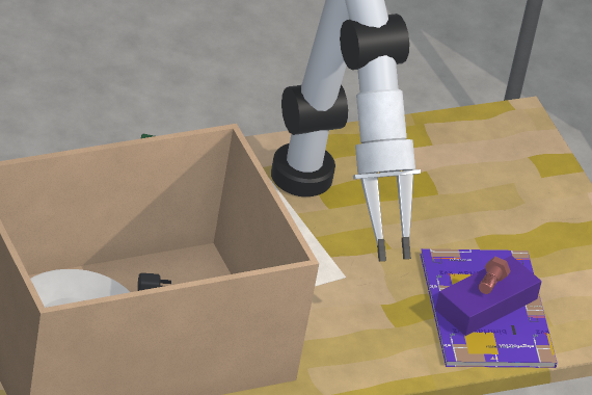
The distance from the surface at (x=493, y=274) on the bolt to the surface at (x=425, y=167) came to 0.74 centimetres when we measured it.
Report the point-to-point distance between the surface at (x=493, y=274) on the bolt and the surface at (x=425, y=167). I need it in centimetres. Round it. Roughly 32 centimetres. The 0.74 centimetres figure must have the wrong number or unit.
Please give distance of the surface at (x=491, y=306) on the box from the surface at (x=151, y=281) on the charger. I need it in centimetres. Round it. 48 centimetres
